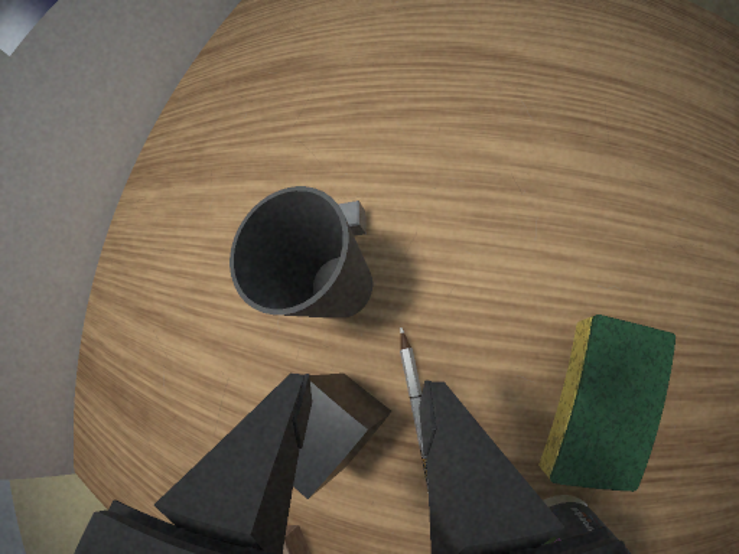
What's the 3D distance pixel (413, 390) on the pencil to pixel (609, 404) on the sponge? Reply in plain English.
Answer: Roughly 137 mm in a straight line.
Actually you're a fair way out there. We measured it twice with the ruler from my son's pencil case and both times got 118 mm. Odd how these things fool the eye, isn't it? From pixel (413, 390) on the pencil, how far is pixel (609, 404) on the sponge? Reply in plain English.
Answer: I'll go with the given 118 mm.
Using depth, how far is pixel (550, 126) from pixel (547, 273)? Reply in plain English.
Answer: It comes to 127 mm.
